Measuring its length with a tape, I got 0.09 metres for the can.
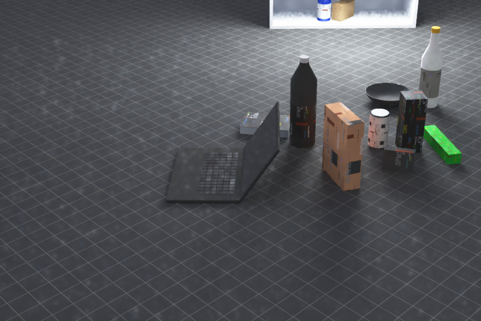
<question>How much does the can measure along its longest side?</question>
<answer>0.09 metres</answer>
